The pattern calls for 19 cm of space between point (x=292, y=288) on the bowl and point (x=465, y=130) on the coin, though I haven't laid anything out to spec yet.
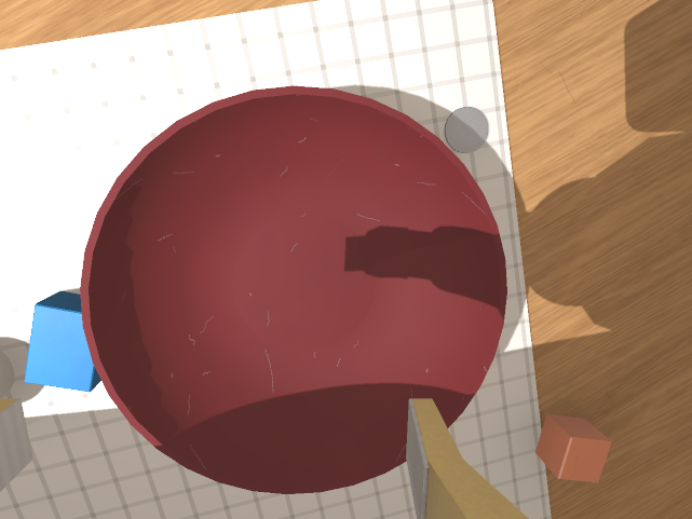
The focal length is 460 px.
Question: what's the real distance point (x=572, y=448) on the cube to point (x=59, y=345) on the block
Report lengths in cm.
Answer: 26 cm

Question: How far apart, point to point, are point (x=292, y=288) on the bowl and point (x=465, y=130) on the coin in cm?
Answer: 11.9 cm

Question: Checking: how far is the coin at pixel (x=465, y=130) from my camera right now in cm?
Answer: 22.8 cm

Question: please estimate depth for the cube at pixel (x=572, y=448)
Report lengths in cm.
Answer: 24.4 cm

